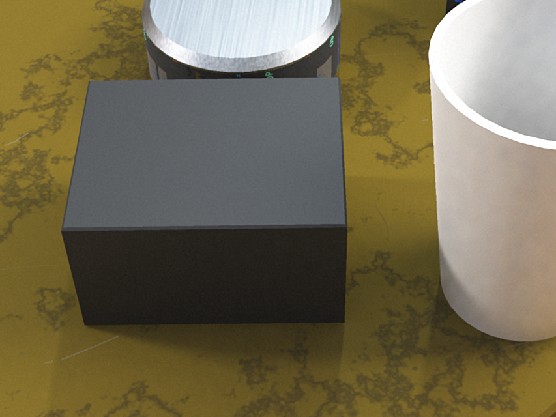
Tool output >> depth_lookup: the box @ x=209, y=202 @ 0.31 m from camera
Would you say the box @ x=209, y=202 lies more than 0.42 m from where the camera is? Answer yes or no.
no
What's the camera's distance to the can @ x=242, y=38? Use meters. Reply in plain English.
Depth: 0.38 m.
